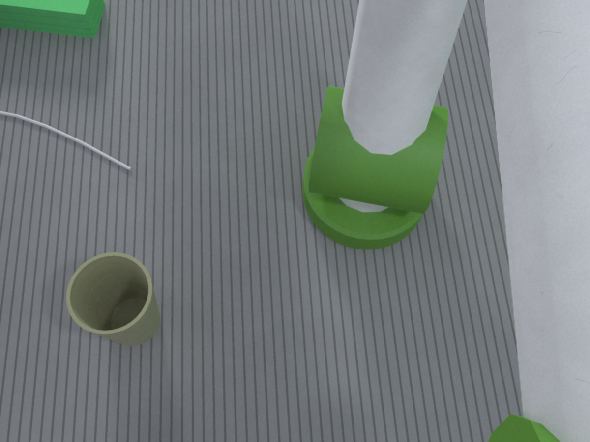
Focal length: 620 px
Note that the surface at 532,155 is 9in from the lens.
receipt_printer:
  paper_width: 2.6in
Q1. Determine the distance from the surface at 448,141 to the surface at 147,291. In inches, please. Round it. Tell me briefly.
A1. Straight-line distance, the surface at 448,141 to the surface at 147,291: 15in.

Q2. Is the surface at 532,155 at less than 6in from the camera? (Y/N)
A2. N.

